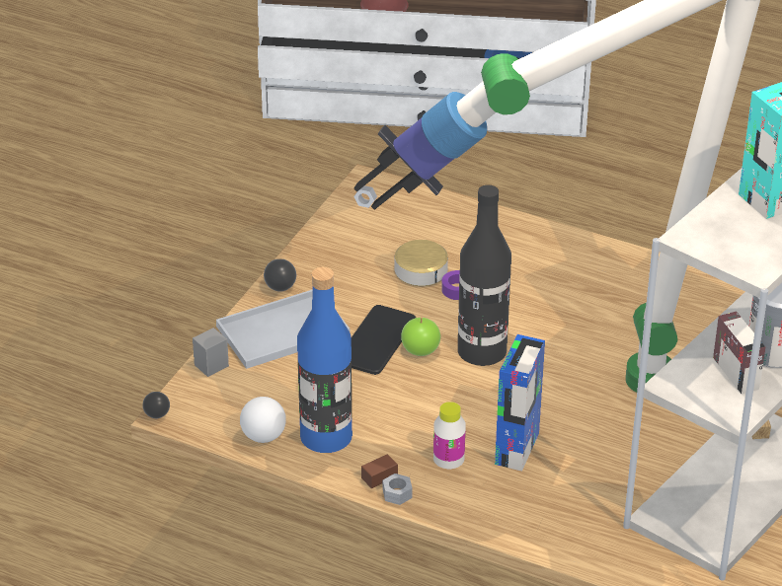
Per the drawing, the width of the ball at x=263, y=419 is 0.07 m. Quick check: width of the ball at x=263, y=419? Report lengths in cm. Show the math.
True span ≈ 7.0 cm (as stated)
No estimate is needed, so the answer is 7.0 cm.
